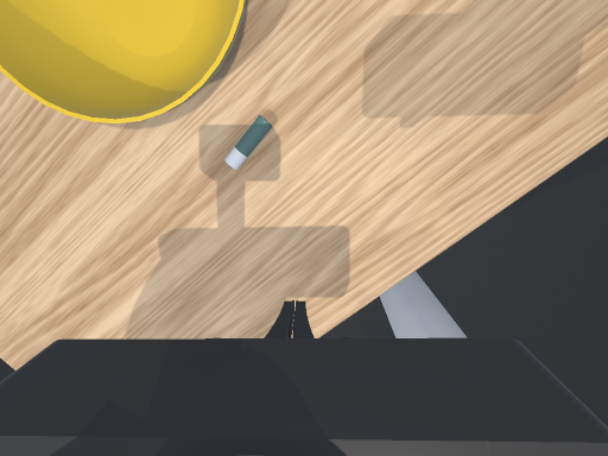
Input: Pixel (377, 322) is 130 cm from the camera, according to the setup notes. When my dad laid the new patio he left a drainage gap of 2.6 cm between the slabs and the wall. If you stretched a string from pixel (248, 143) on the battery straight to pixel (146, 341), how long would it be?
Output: 25.8 cm
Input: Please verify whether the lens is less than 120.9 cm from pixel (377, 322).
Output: no
